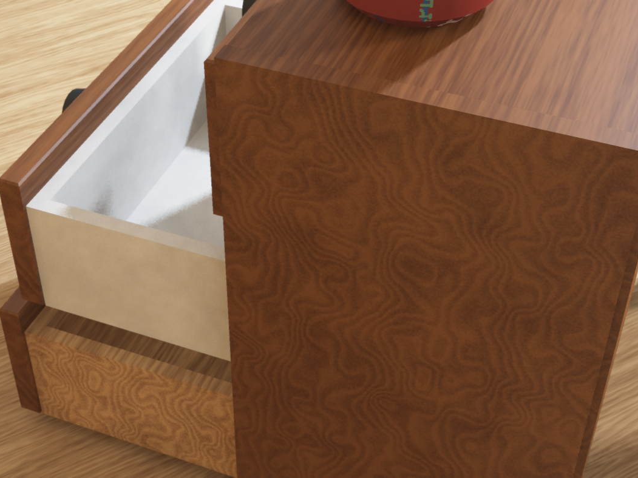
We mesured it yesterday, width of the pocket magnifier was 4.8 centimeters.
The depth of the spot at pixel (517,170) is 39.8 centimeters.
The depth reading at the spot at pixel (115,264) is 53.4 centimeters.
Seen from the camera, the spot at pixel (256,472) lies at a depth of 56.8 centimeters.
